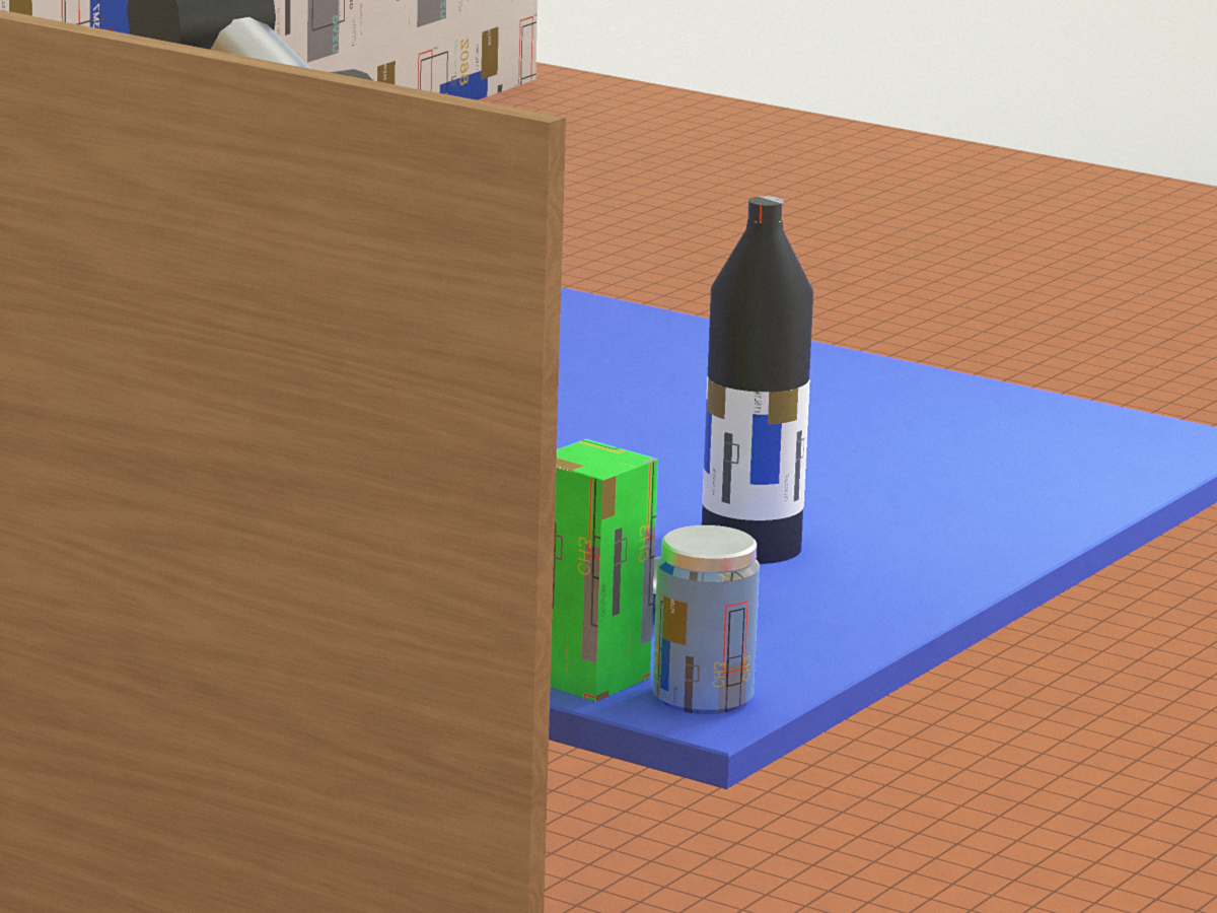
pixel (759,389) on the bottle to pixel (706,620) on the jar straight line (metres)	0.37
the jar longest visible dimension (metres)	0.15
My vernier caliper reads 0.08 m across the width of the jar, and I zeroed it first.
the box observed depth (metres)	3.39
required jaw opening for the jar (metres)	0.08
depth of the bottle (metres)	3.69
